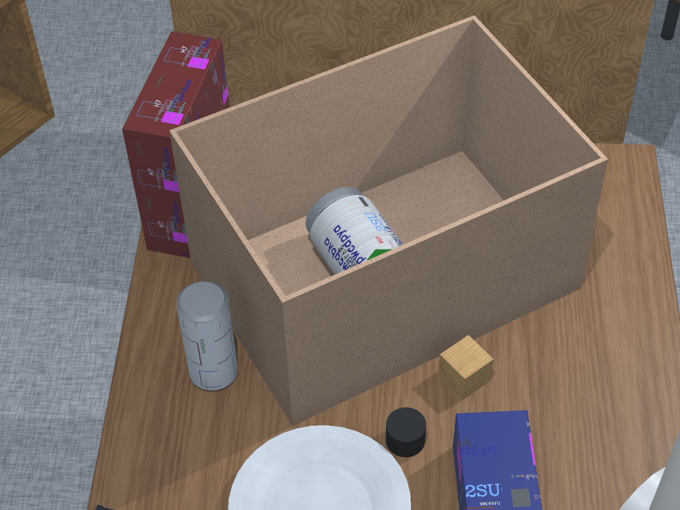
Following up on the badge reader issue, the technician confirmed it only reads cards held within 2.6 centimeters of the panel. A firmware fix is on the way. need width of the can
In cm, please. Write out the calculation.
Distance from the camera ~ 135.0 cm
Edge pixels: (182, 339), (232, 332)
Size in the image = sqrt((232 - 182)**2 + (339 - 332)**2) = 50 px
Focal length ~ 1300 px
Real size = distance from the camera * size in the image / focal length = 135.0 * 50 / 1300 = 5.2 cm
